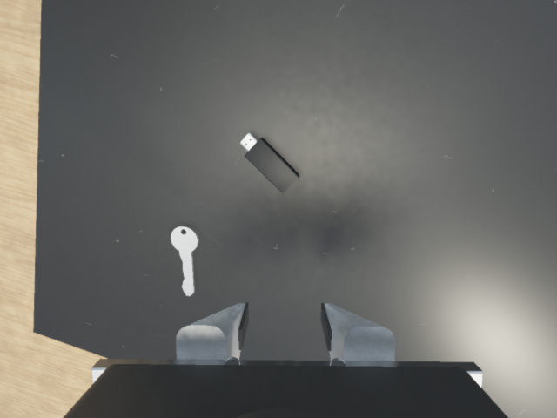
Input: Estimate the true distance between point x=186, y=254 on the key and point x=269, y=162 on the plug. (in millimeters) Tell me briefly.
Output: Just about 87mm.
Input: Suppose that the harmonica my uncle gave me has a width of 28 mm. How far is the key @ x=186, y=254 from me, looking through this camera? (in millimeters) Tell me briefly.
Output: Maybe 214mm.
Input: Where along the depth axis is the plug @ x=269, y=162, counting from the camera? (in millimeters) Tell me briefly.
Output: It's about 182mm away.
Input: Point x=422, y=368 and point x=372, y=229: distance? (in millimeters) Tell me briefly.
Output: 105mm
